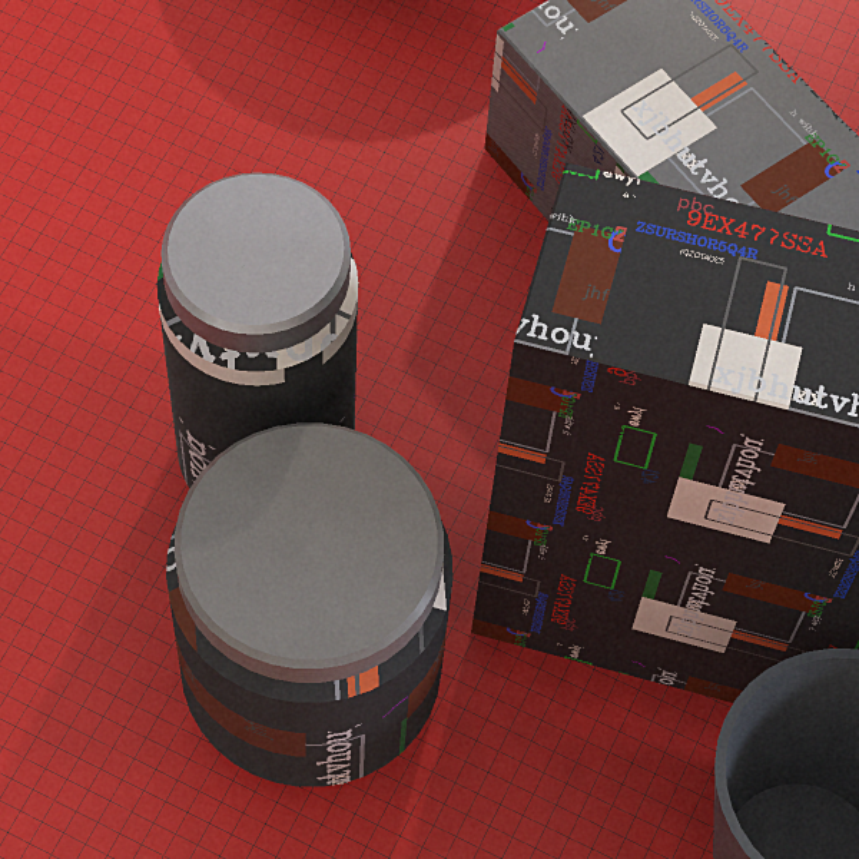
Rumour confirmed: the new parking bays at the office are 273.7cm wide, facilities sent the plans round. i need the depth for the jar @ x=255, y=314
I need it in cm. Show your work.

True size ≈ 5.8 cm
Edge pixels: (164, 337), (357, 312)
Apparent size = sqrt((357 - 164)^2 + (337 - 312)^2) = 195 px
Focal length ≈ 2310 px
Distance = focal length * true size / apparent size = 2310 * 5.8 / 195 = 68.7 cm
